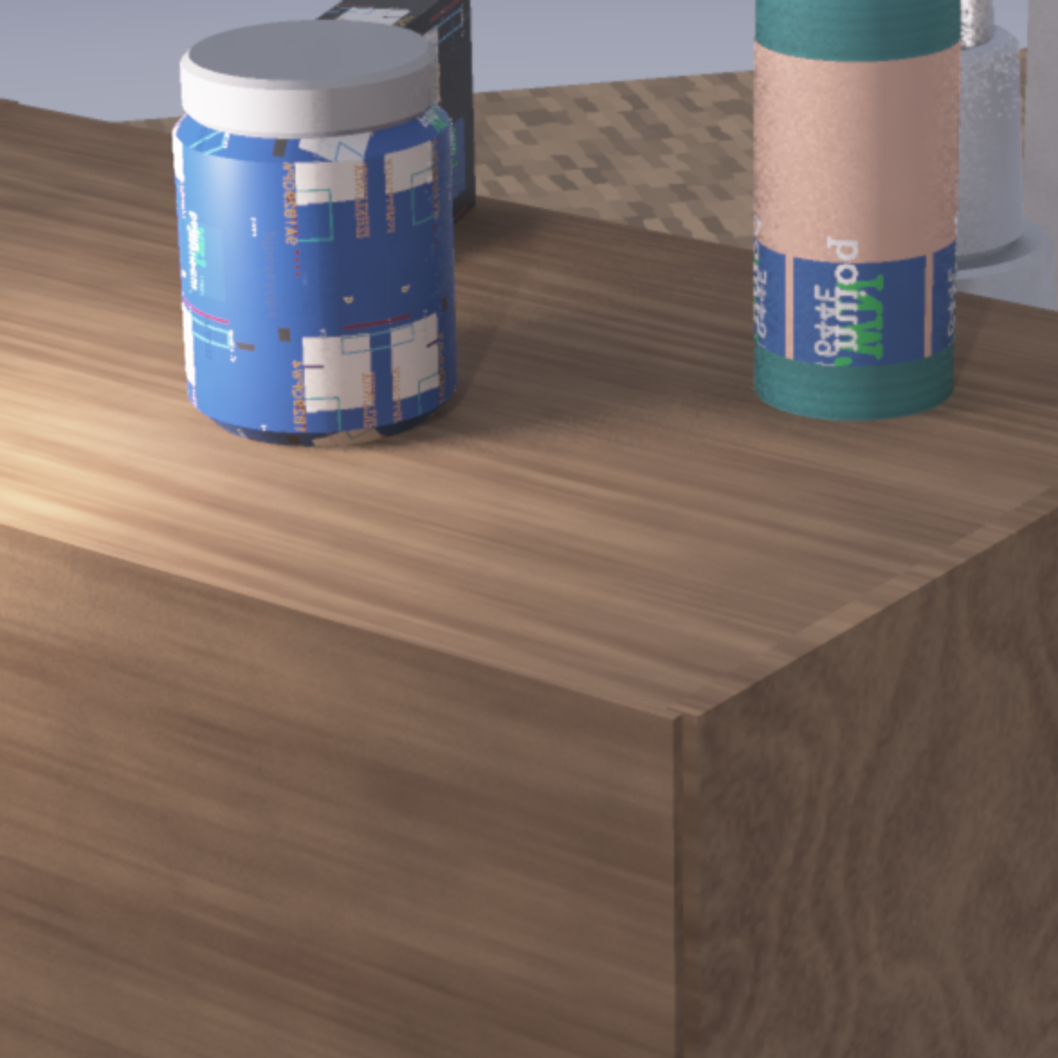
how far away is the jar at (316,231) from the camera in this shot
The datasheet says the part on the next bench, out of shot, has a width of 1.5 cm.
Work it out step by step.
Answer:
Physical size ≈ 7.0 cm
Endpoints: (178, 237), (450, 228)
Size in the image = √((450 - 178)² + (237 - 228)²) = 272 px
Focal length ≈ 3870 px
Distance = focal length · physical size / size in the image = 3870 · 7.0 / 272 = 99.6 cm
